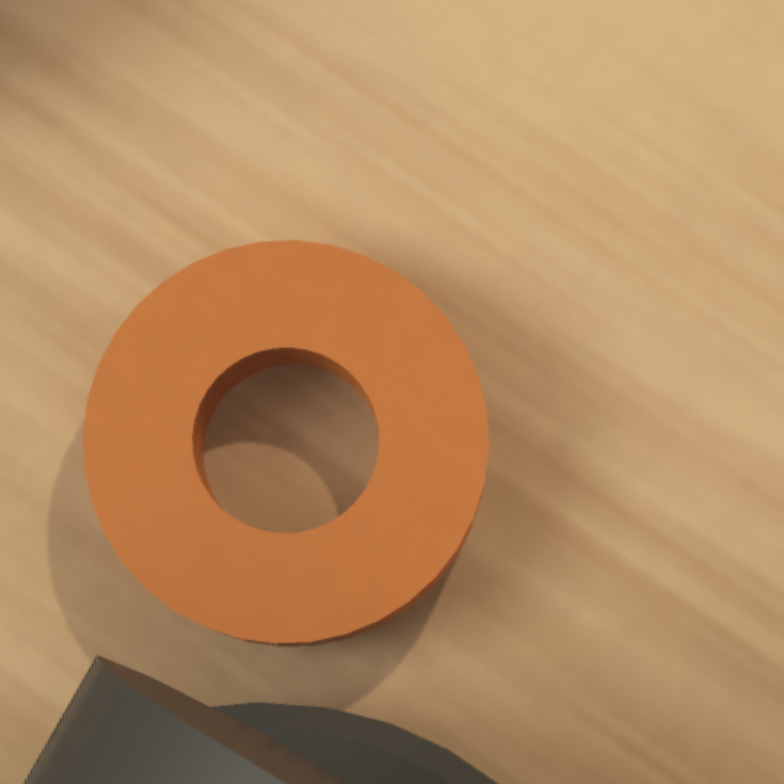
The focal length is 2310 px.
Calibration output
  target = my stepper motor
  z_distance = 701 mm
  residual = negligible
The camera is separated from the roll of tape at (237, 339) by 396 mm.
